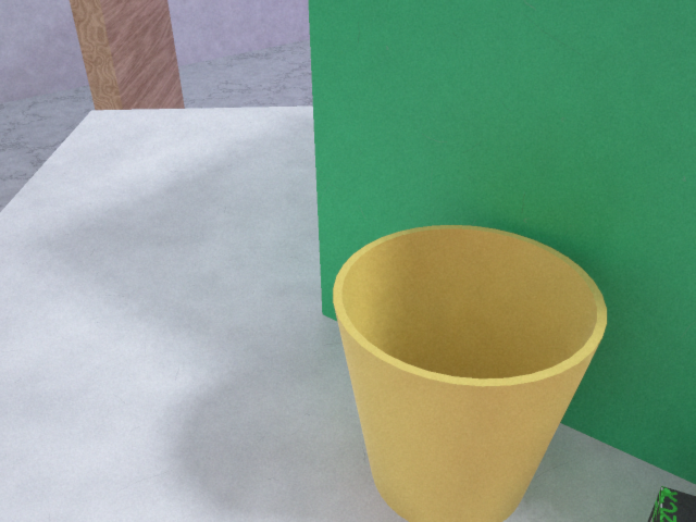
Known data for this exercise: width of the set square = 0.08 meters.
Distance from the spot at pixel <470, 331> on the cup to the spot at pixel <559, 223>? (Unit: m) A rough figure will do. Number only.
0.06
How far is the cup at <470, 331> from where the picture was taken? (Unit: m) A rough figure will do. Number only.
0.27
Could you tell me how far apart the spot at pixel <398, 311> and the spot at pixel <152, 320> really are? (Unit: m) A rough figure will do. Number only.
0.16
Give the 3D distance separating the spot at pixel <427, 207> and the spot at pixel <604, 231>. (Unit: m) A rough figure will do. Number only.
0.07
